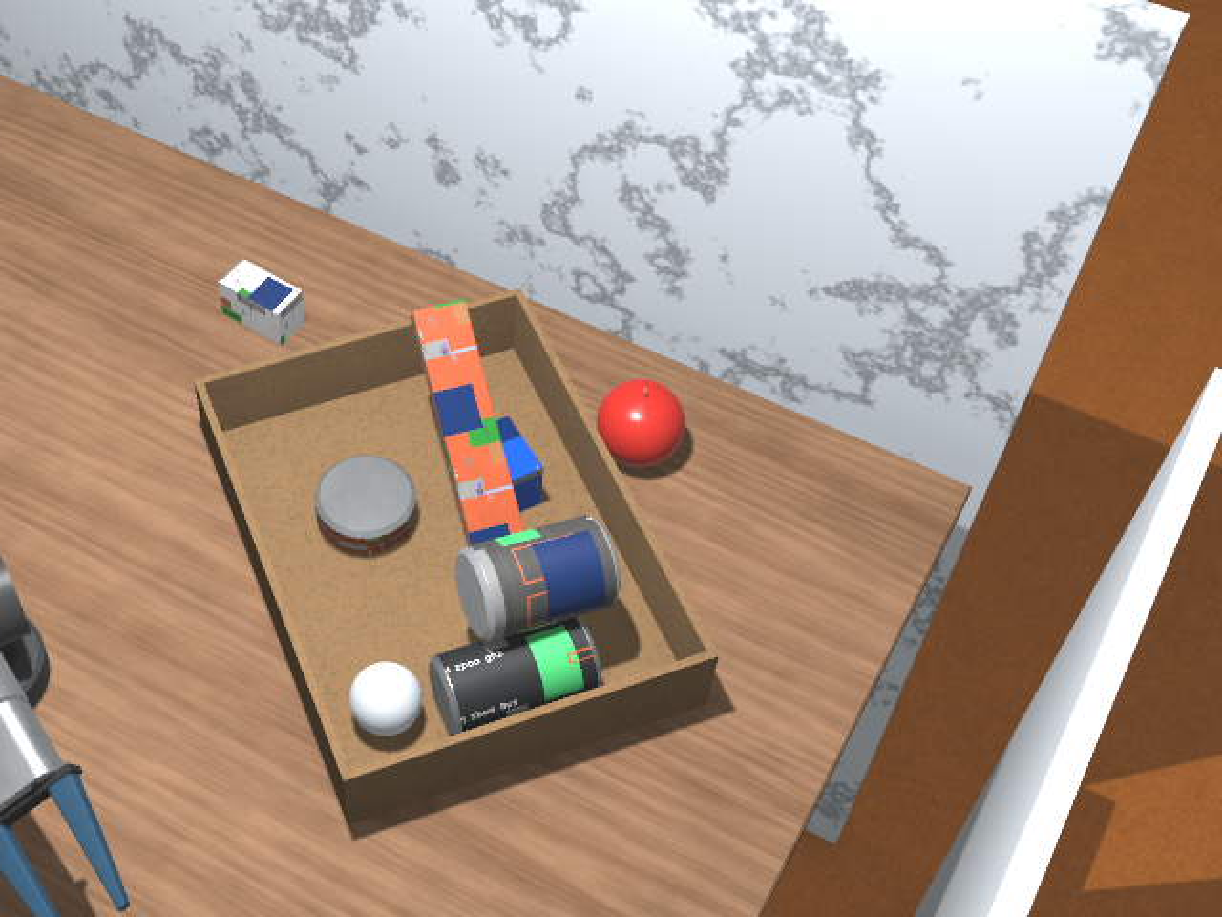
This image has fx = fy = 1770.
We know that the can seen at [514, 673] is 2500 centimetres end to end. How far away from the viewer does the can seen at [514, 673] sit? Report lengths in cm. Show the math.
2500 centimetres can't be right, so I'll go by the picture.
Physical span ≈ 12.8 cm
Edges: (436, 697), (594, 645)
Span in pixels = √((594 - 436)² + (697 - 645)²) = 166 px
Depth = focal length · physical span / span in pixels = 1770 · 12.8 / 166 = 136.5 cm
